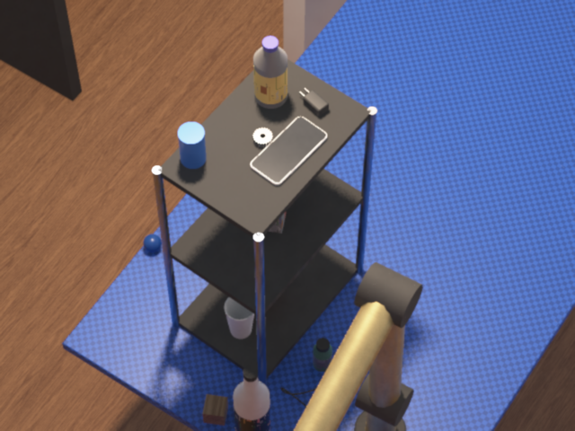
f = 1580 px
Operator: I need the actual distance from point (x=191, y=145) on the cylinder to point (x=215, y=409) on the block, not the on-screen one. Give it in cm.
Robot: 71
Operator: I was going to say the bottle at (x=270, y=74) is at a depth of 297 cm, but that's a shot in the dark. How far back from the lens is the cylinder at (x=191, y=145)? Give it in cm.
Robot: 298
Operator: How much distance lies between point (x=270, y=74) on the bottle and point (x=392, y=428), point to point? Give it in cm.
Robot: 83
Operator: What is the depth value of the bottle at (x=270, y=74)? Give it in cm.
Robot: 303
